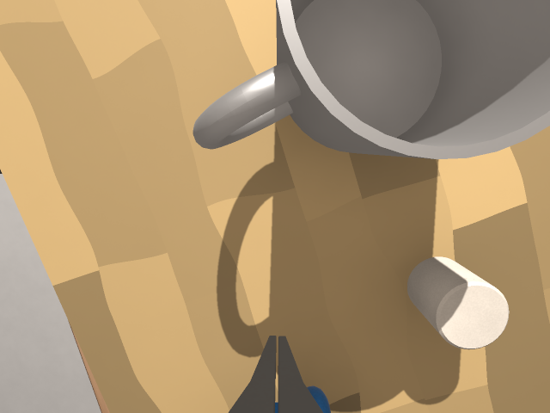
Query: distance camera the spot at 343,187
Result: 18.2 centimetres
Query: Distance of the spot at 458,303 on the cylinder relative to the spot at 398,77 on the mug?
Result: 10.6 centimetres
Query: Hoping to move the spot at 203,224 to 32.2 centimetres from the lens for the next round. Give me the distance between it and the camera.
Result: 18.6 centimetres
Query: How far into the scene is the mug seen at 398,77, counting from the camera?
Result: 16.9 centimetres
